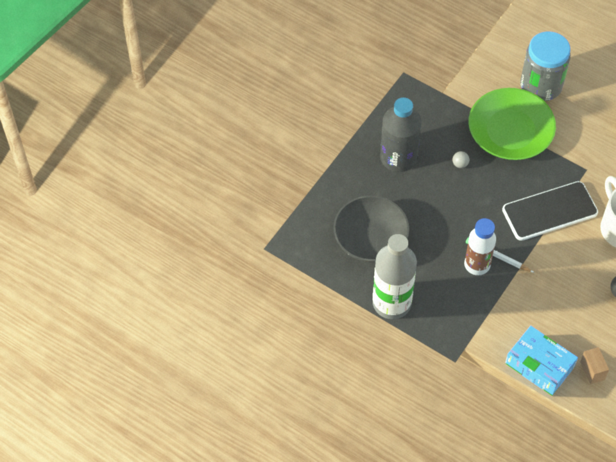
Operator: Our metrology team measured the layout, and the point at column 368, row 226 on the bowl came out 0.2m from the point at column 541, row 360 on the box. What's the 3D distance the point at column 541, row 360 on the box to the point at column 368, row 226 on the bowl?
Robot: 0.2m
